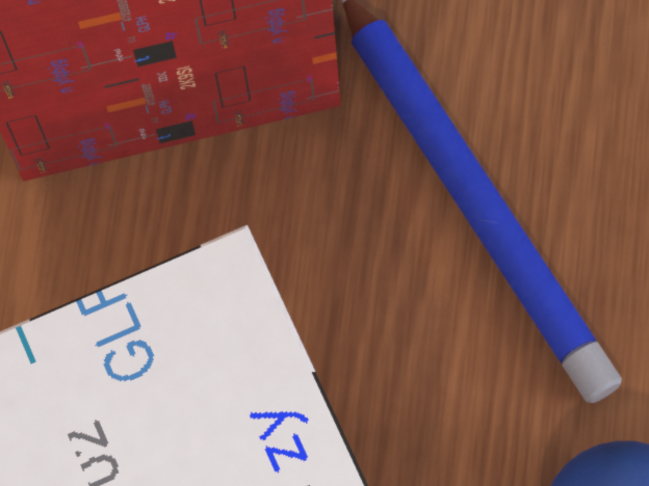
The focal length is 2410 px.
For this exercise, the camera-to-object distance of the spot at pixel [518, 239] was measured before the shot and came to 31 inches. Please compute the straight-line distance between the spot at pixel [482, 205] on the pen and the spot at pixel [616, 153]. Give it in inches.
2.1 inches
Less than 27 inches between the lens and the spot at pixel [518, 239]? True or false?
false
